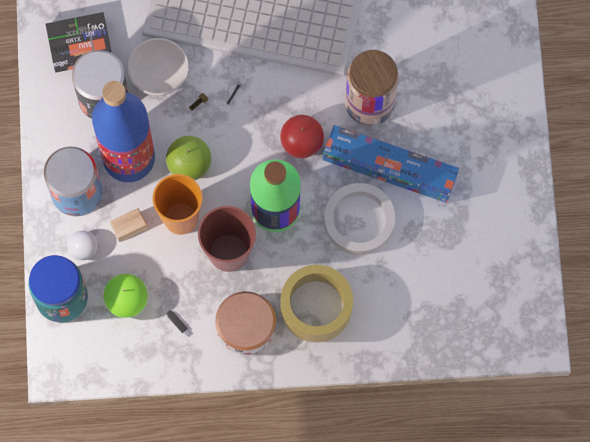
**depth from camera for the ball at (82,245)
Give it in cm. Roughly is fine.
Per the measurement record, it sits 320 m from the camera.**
That 320 m doesn't fit this picture. I'd estimate 318 centimetres.

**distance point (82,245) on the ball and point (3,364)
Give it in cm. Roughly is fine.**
About 78 centimetres.

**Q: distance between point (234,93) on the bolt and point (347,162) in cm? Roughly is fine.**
About 20 centimetres.

